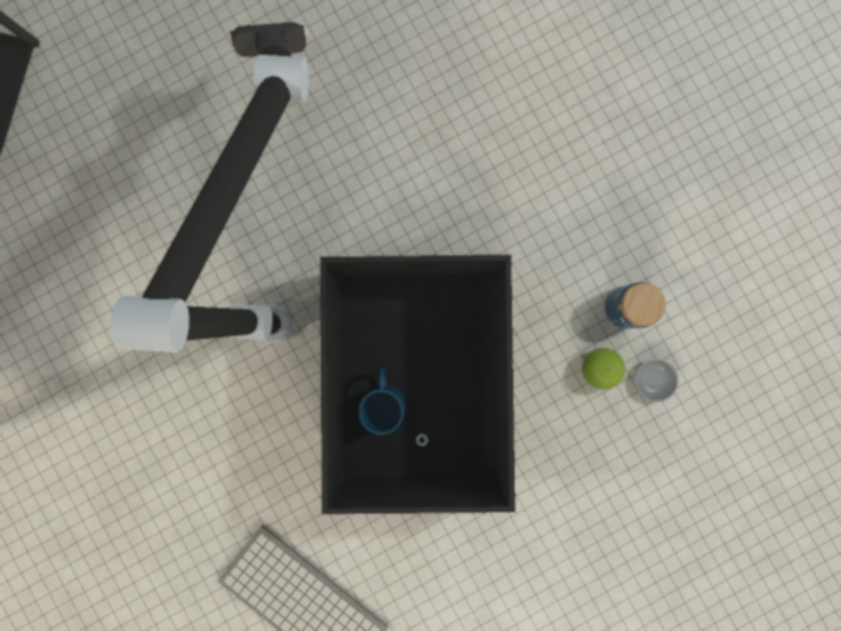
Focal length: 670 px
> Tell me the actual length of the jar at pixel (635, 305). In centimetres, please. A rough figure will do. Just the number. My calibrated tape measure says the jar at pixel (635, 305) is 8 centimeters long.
8
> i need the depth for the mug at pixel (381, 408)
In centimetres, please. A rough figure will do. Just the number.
92
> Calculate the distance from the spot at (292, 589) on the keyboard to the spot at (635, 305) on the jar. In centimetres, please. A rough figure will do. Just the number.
59
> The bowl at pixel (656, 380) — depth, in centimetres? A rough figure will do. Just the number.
92
